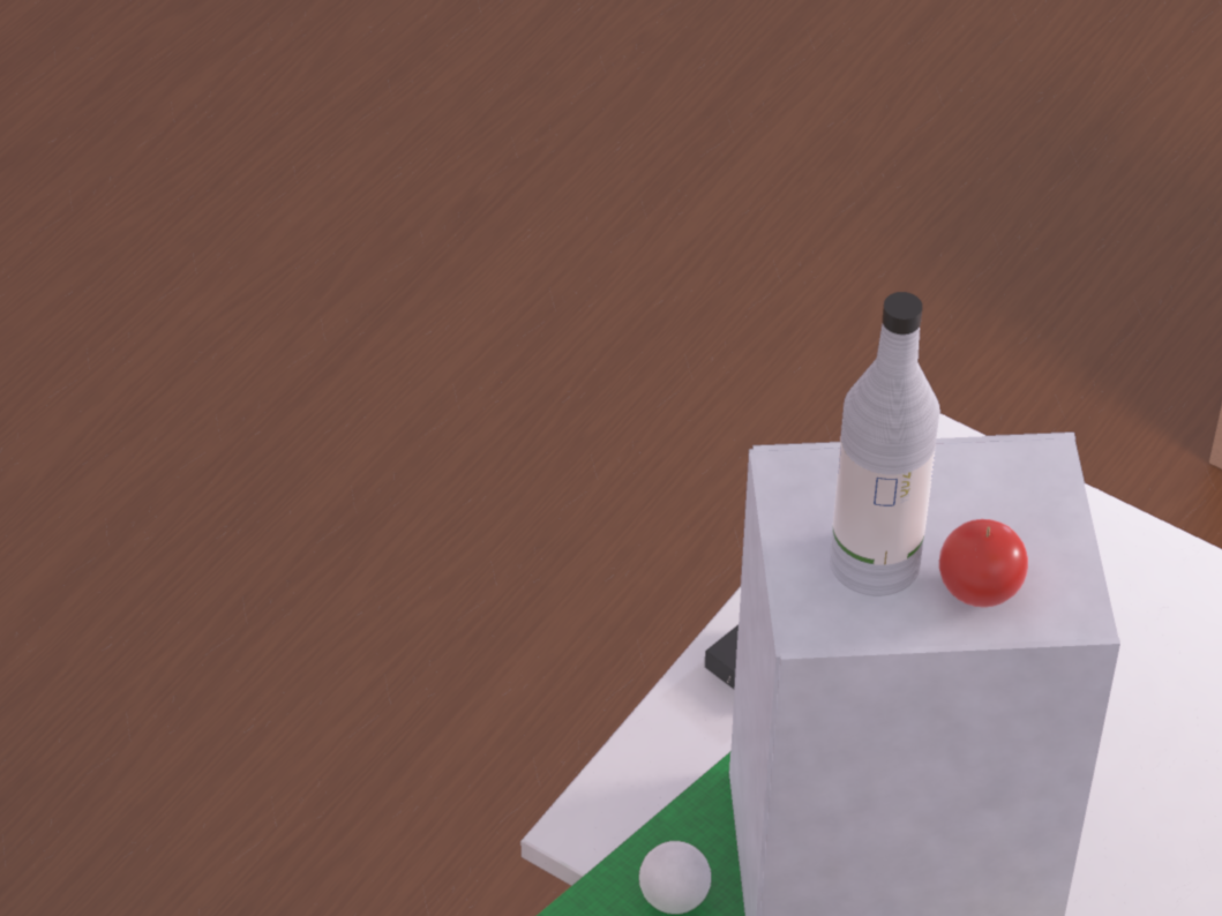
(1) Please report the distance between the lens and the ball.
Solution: 2.91 m
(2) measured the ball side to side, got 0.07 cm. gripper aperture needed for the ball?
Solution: It looks closer to 0.07 m, so I'd double-check that 0.07 cm.
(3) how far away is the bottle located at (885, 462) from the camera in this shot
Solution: 2.49 m
